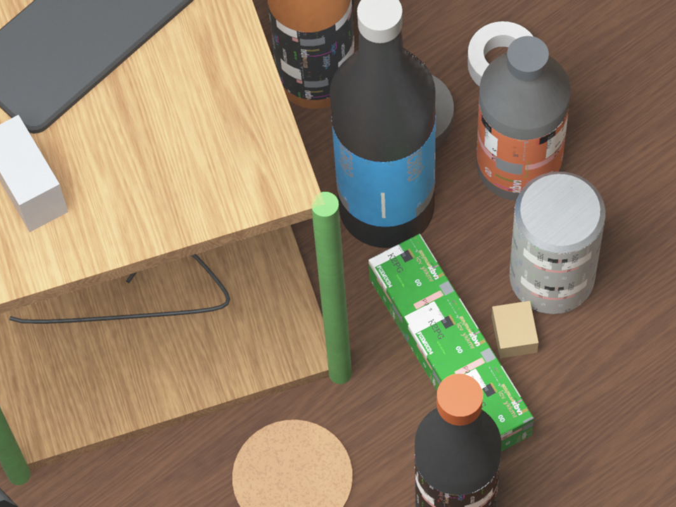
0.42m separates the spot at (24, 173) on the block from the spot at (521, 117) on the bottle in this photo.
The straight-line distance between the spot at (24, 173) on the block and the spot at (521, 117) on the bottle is 0.42m.
